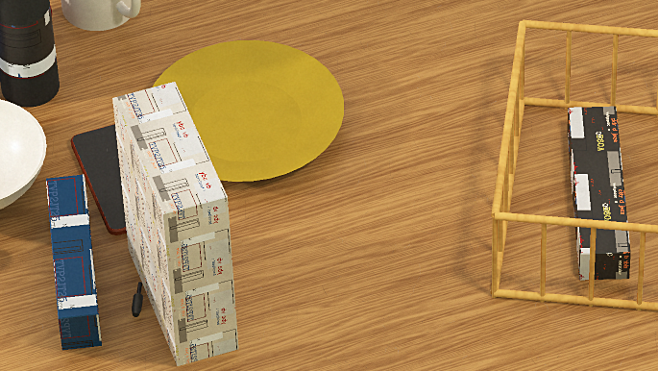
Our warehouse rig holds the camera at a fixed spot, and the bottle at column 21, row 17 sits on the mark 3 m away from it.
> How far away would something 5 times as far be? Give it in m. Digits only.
15
